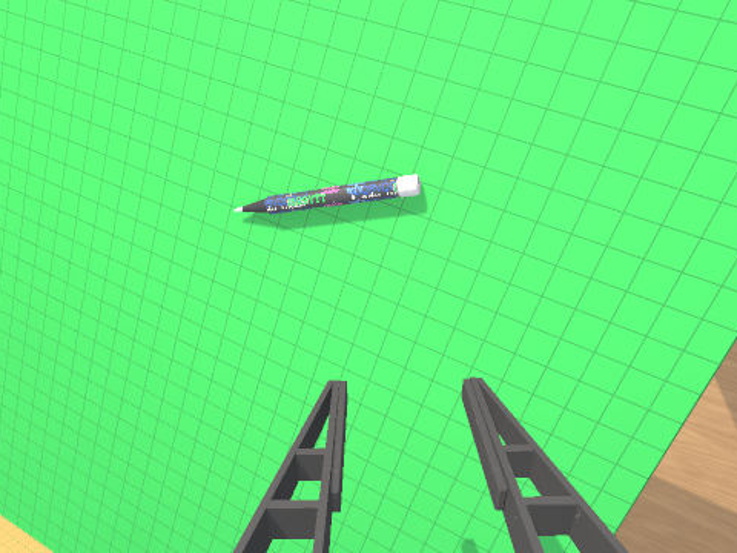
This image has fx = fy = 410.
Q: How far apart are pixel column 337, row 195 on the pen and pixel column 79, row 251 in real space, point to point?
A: 206 mm
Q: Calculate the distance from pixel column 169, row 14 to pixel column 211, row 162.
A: 88 mm
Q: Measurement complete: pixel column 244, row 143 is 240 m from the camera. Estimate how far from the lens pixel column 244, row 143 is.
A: It looks closer to 241 mm, so I'd double-check that 240 m.
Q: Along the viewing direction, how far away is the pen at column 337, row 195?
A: 219 mm
